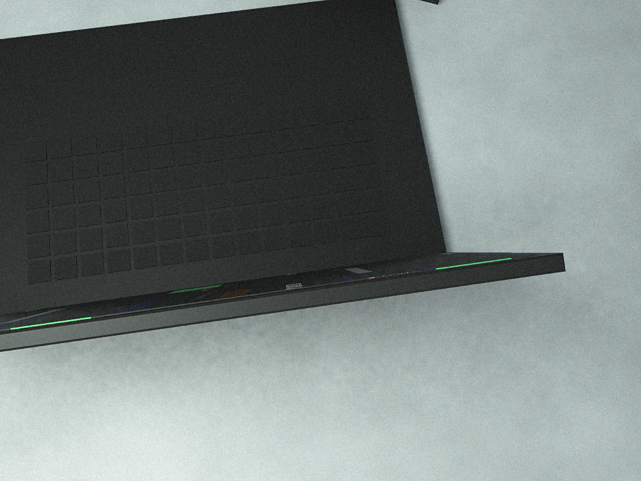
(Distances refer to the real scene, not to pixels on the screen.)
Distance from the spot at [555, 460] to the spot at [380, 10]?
368 mm.
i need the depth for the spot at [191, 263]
491 mm.
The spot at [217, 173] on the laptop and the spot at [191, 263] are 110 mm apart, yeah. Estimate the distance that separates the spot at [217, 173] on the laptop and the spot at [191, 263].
110 mm.
